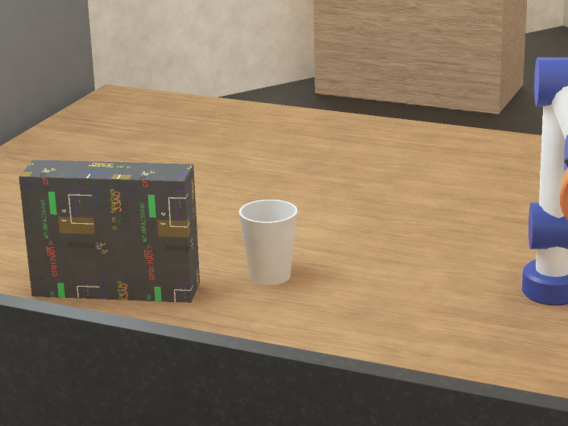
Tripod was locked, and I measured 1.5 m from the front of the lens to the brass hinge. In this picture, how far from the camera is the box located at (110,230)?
1.77 m
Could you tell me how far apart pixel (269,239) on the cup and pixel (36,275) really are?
0.31 m
